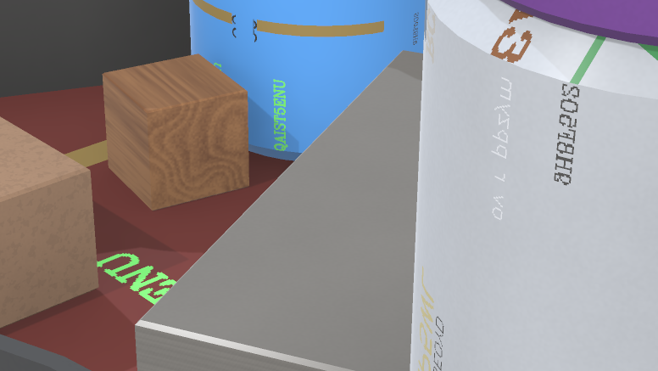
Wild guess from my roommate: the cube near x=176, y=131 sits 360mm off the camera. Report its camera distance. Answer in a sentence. It's roughly 441mm from the lens.
